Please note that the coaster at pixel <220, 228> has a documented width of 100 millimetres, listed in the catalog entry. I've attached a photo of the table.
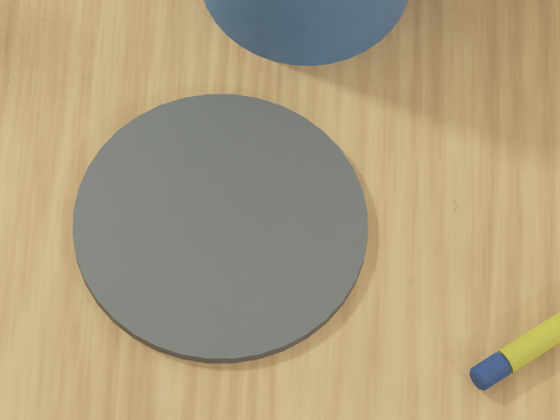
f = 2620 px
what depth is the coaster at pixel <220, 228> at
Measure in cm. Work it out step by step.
Real size ≈ 10.0 cm, as given
Edges: (73, 228), (367, 228)
Size in the image = 367 - 73 = 294 px
Depth = focal length · real size / size in the image = 2620 · 10.0 / 294 = 89.1 cm
